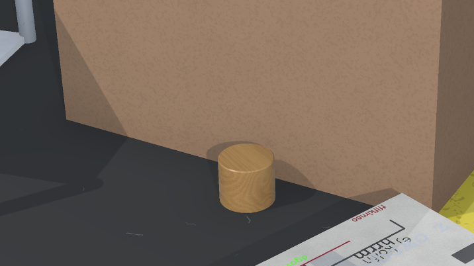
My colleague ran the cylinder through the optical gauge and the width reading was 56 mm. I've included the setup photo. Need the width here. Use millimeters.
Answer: 56
